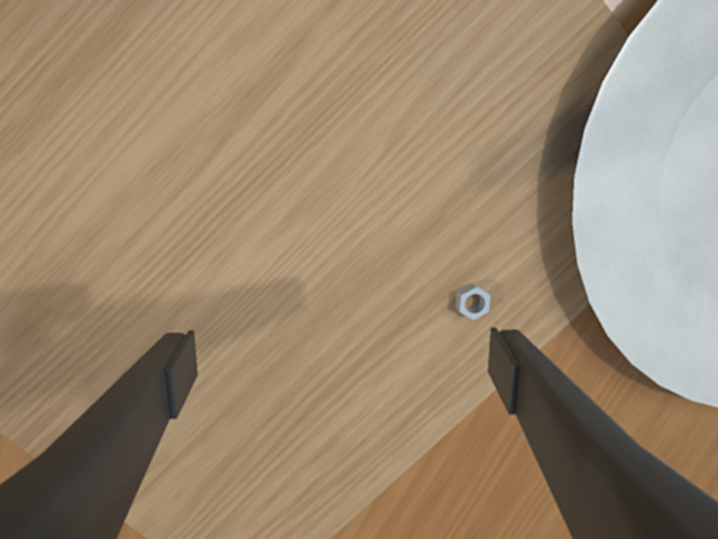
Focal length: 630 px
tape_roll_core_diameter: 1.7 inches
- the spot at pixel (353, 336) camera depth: 11 inches
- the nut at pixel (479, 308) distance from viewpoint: 11 inches
